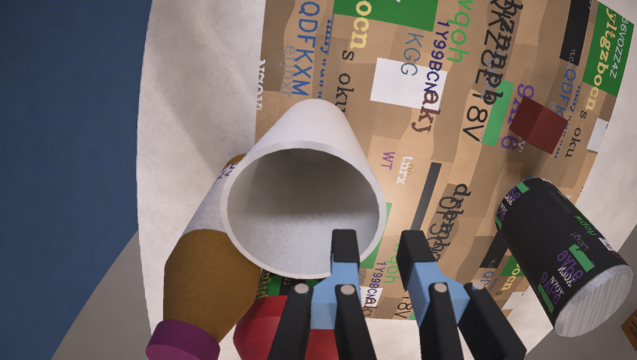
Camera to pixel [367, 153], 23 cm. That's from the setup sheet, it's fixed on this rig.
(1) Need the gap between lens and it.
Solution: From what you told me, 23 cm.
